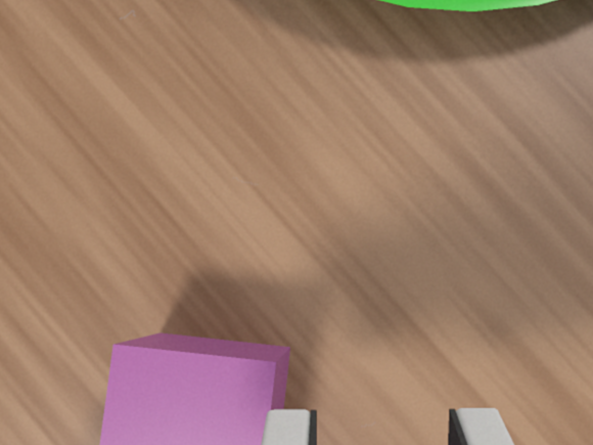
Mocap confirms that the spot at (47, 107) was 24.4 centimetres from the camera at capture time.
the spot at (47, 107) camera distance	24.4 centimetres
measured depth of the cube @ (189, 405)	18.5 centimetres
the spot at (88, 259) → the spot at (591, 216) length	17.5 centimetres
